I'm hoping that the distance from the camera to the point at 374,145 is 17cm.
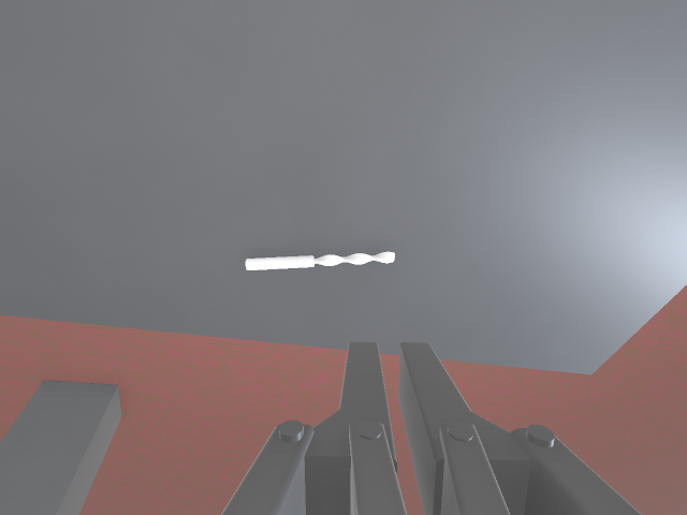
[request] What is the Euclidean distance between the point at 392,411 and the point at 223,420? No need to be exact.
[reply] 76cm.
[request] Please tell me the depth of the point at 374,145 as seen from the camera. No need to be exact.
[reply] 14cm.
